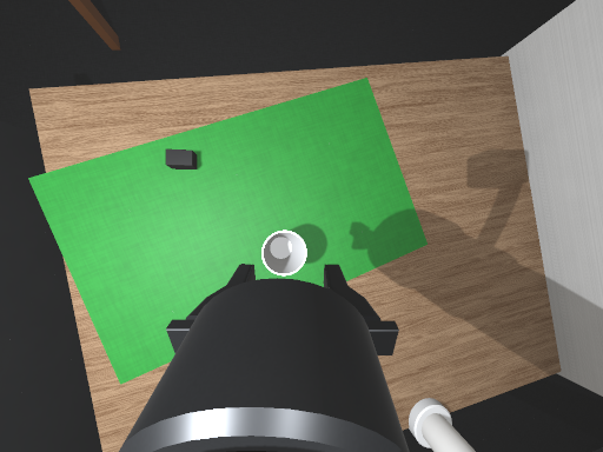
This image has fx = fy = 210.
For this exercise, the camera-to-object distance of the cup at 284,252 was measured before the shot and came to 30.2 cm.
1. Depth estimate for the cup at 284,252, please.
30.2 cm
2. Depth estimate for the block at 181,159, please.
around 26.7 cm
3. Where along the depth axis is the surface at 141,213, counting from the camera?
around 27.7 cm
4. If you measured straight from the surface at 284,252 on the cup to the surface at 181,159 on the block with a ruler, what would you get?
around 18 cm
